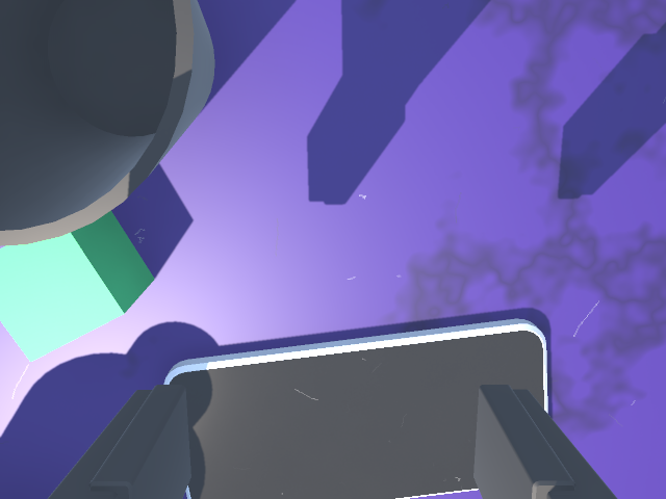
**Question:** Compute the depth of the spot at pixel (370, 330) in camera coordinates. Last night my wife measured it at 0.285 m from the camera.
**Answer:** 0.285 m

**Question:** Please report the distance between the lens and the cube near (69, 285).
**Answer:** about 0.227 m

